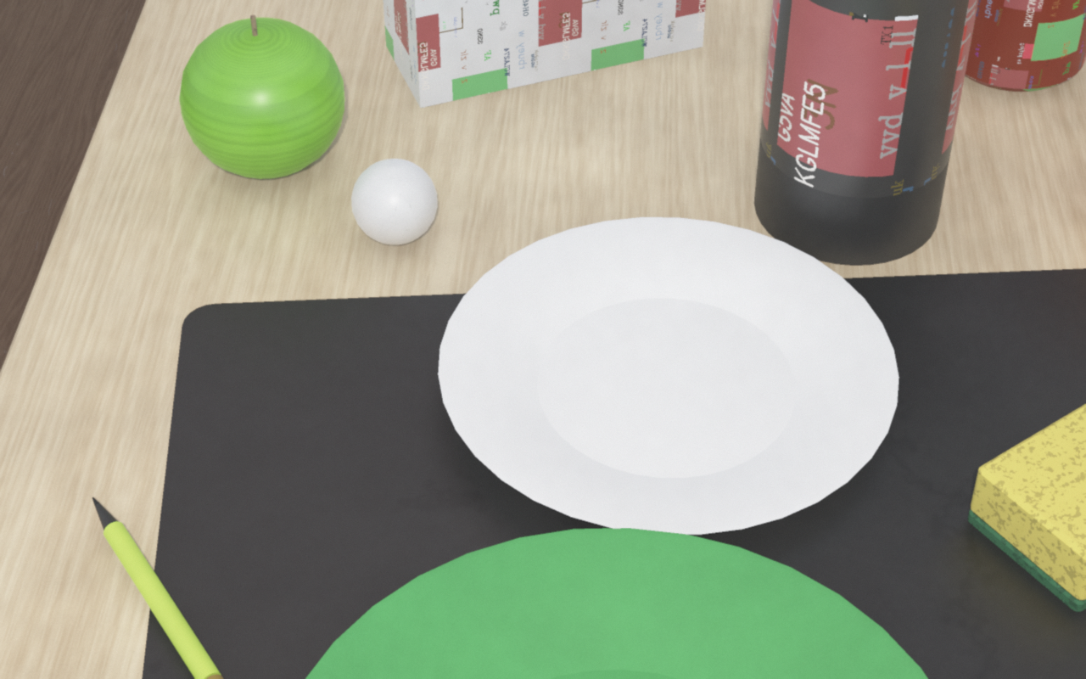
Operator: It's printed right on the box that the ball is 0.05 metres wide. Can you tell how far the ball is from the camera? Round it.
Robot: 1.11 metres.
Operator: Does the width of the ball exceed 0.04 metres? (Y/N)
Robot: Y.
